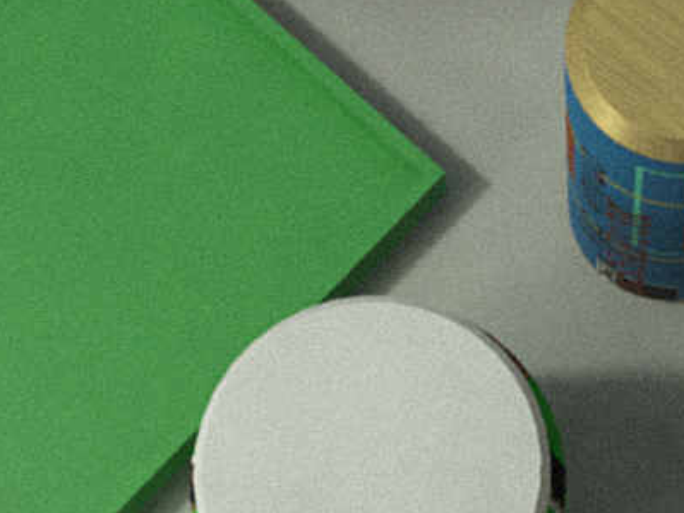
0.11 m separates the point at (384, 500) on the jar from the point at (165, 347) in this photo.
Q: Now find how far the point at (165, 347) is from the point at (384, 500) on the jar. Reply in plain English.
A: The Euclidean distance from the point at (384, 500) on the jar to the point at (165, 347) measures 0.11 m.
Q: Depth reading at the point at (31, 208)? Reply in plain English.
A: The camera sees the point at (31, 208) at a depth of 0.57 m.
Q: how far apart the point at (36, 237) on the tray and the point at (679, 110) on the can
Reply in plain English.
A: Measured in 3D, the distance from the point at (36, 237) on the tray to the point at (679, 110) on the can is 0.166 m.
